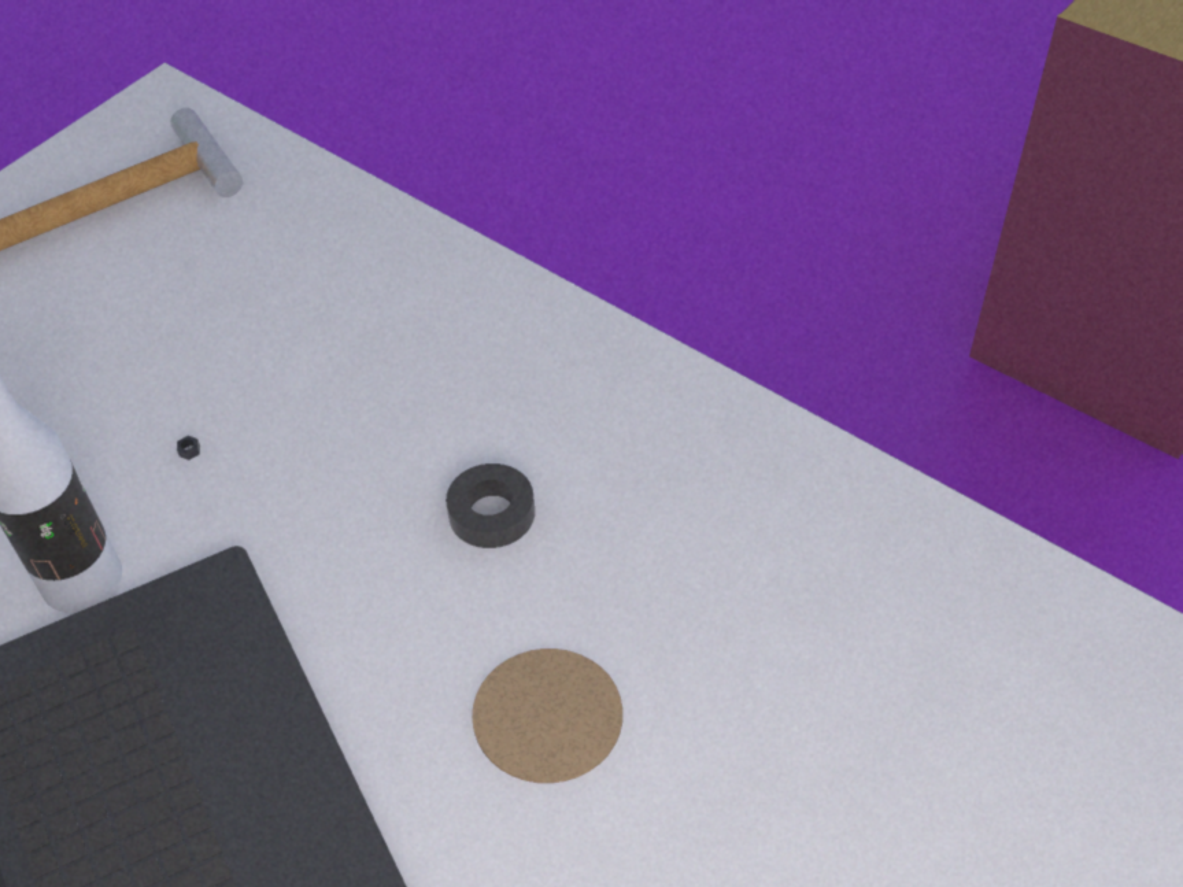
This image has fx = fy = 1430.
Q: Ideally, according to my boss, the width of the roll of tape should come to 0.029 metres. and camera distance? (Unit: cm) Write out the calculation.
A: True size ~ 6.2 cm
Edges: (447, 505), (533, 505)
Size in pixels = 533 - 447 = 86 px
Distance from the camera = focal length * true size / size in pixels = 1430 * 6.2 / 86 = 103.1 cm
